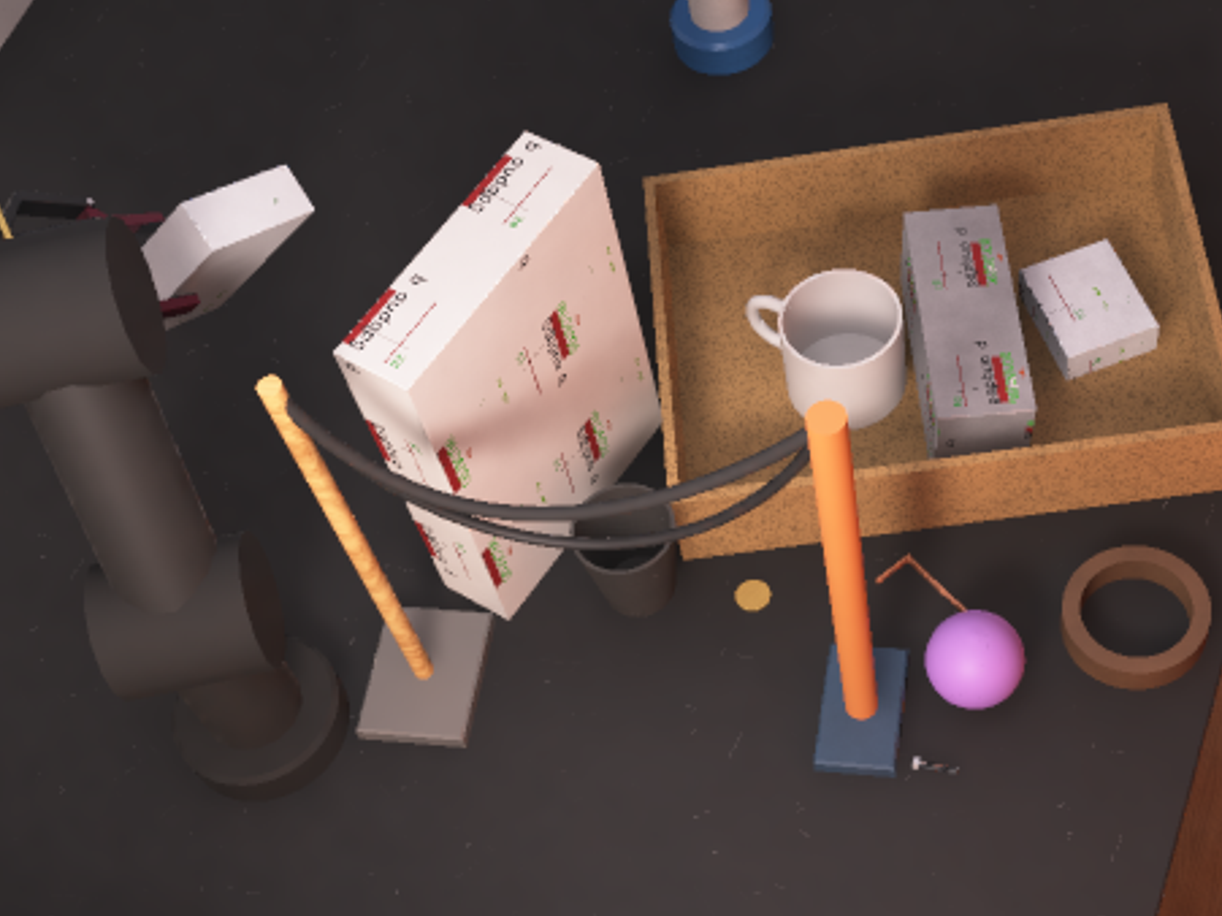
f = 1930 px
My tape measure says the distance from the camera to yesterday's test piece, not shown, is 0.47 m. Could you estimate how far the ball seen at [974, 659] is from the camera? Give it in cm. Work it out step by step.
True size ≈ 6.2 cm
Edge pixels: (928, 659), (1022, 659)
Apparent size = 1022 − 928 = 94 px
Depth = focal length × true size ÷ apparent size = 1930 × 6.2 ÷ 94 = 127.3 cm
